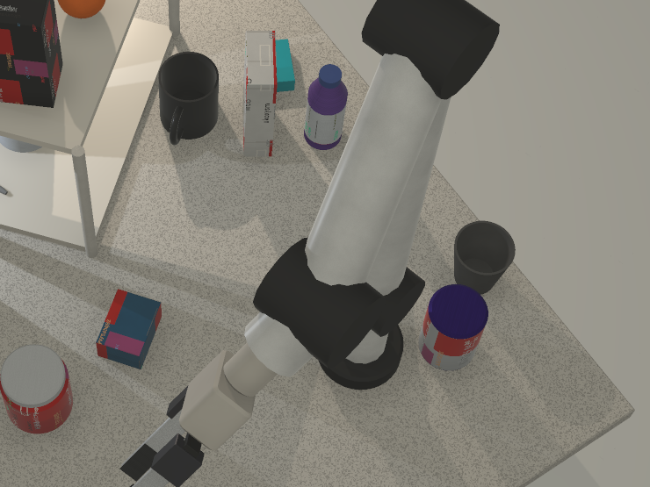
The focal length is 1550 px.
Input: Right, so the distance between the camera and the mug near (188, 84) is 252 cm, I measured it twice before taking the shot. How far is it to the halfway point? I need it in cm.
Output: 126 cm
